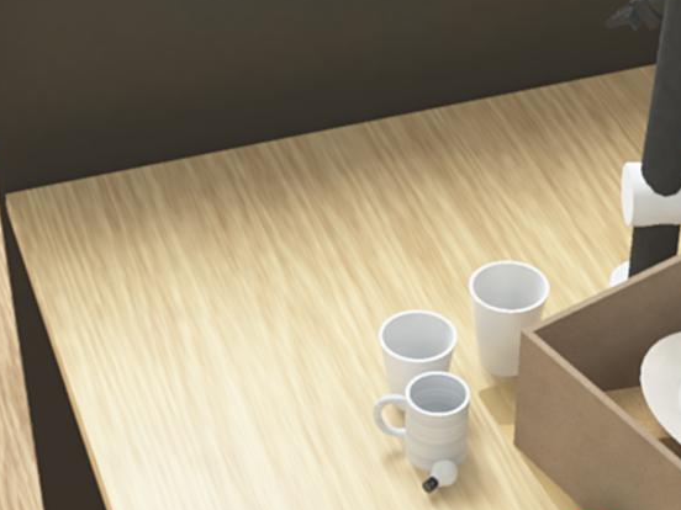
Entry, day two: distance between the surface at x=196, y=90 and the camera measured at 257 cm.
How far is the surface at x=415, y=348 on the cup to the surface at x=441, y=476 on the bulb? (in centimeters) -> 19 cm
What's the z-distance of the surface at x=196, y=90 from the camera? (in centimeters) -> 257 cm
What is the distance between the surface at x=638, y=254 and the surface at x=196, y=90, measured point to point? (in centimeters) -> 63 cm
